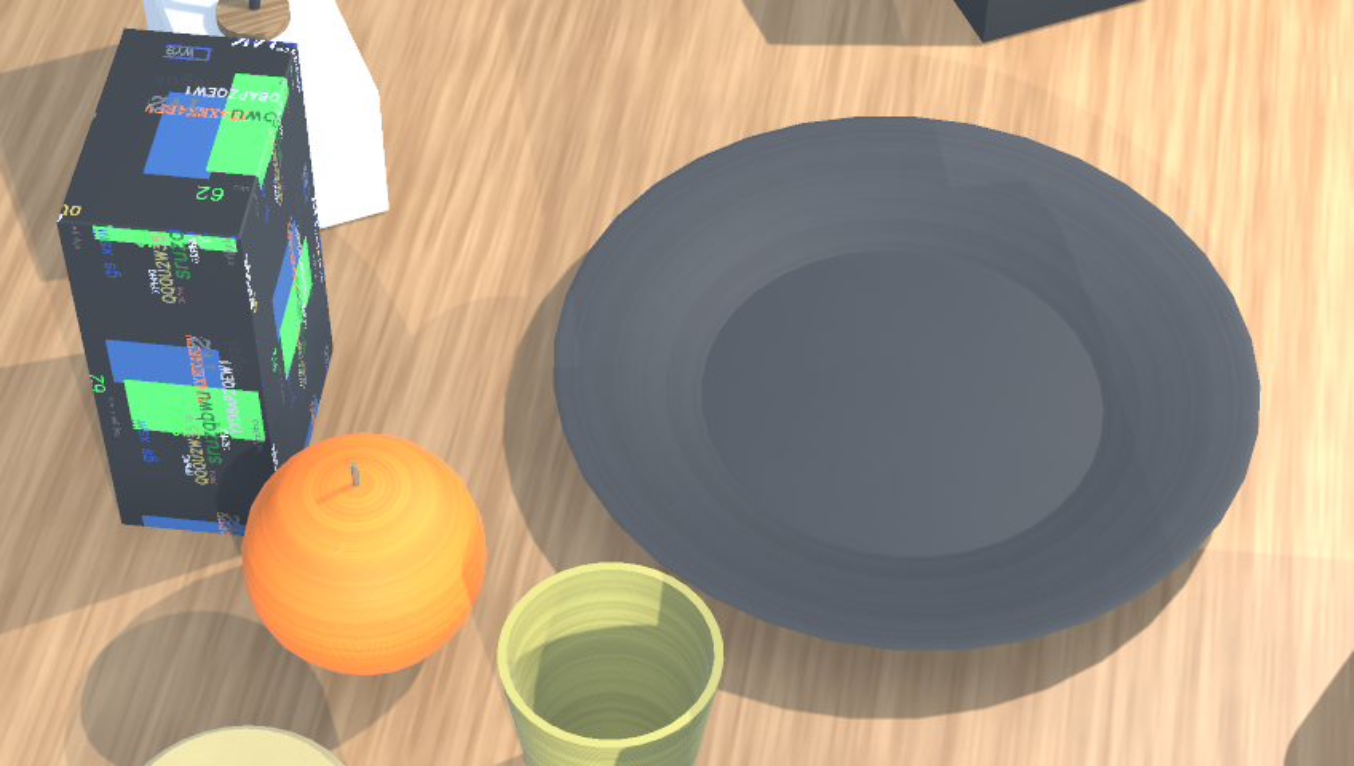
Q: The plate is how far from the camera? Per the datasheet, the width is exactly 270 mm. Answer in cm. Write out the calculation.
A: Real span ≈ 27.0 cm, as given
Endpoints: (554, 383), (1258, 383)
Span in the image = 1258 - 554 = 704 px
Focal length ≈ 2890 px
Distance = focal length × real span / span in the image = 2890 × 27.0 / 704 = 110.8 cm
